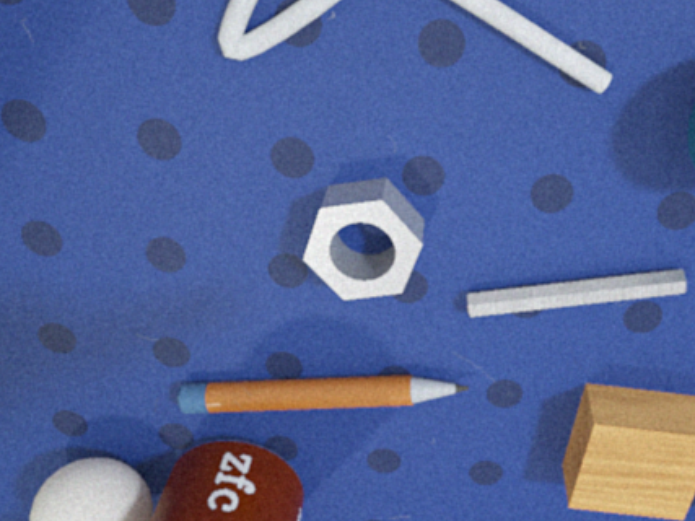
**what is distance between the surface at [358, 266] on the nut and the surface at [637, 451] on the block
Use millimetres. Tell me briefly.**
About 116 millimetres, straight-line.

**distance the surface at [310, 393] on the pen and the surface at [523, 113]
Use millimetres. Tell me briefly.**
It comes to 122 millimetres.

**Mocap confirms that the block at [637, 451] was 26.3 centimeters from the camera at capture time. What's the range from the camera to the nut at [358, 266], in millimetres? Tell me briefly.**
That's 257 millimetres.

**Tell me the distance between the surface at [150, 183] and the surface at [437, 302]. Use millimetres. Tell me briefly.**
I get 100 millimetres.

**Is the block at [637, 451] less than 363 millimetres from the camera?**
Yes

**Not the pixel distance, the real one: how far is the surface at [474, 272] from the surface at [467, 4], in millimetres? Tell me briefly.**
Straight line: 87 millimetres.

